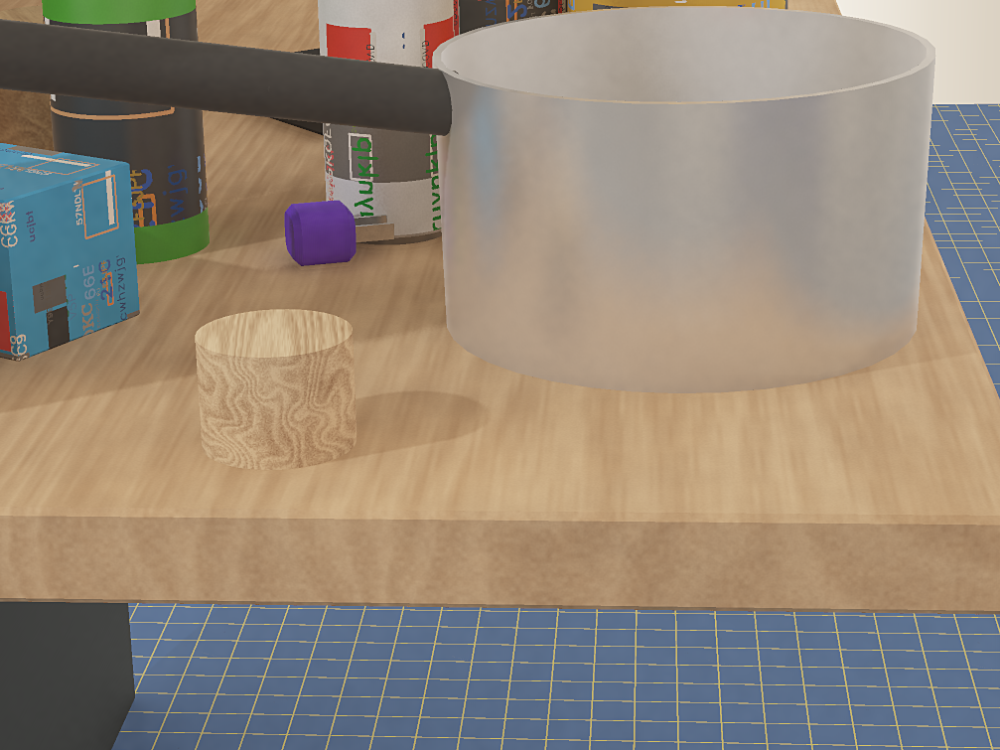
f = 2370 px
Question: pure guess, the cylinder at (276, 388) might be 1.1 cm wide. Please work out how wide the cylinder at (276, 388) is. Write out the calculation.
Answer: Depth ≈ 71.4 cm
Edge pixels: (198, 394), (354, 384)
Size in pixels = √((354 − 198)² + (394 − 384)²) = 156 px
Real size = depth × size in pixels / focal length = 71.4 × 156 / 2370 = 4.7 cm
